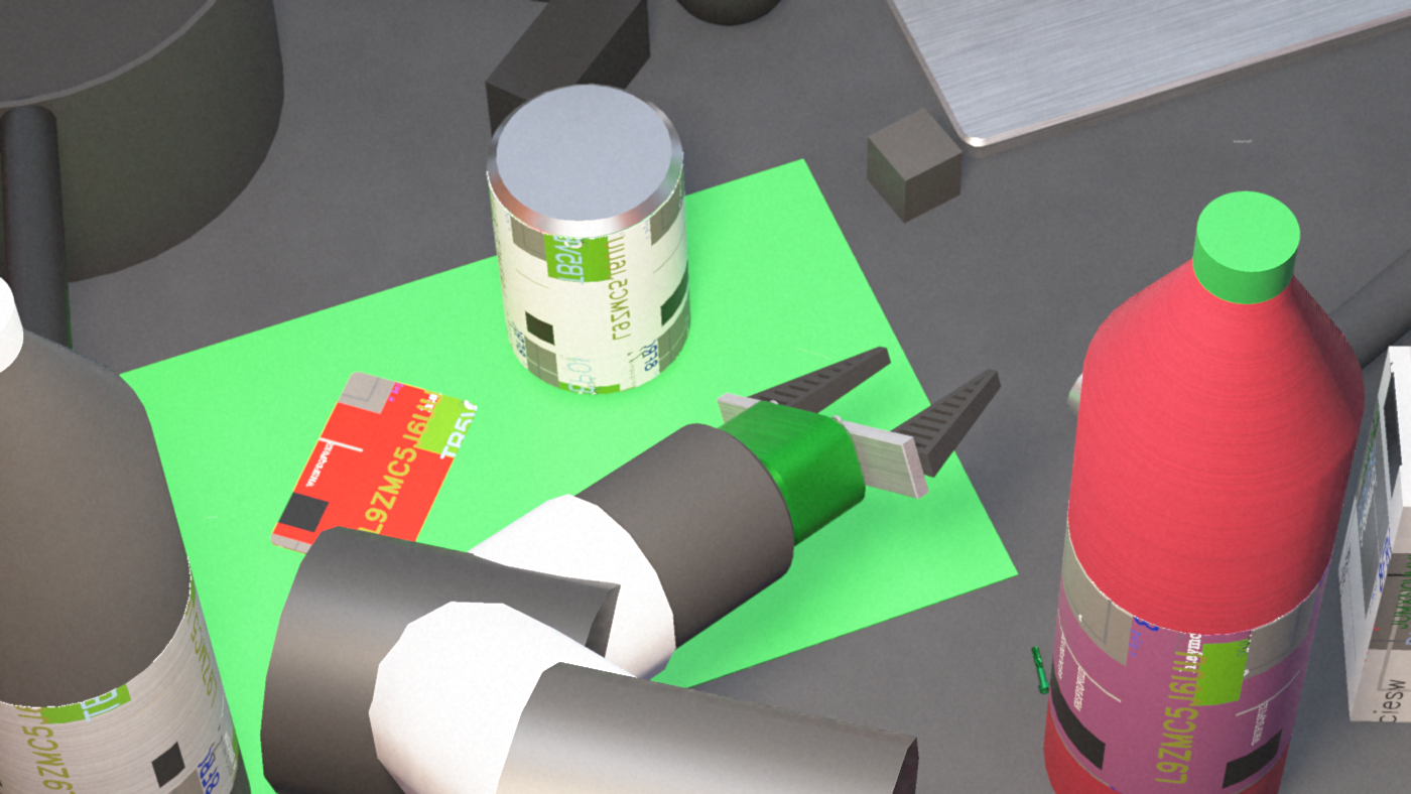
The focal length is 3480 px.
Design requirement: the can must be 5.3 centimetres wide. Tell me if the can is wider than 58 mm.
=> Yes.
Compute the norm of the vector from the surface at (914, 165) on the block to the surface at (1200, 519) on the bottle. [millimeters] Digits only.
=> 364
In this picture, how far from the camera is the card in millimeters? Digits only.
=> 1361
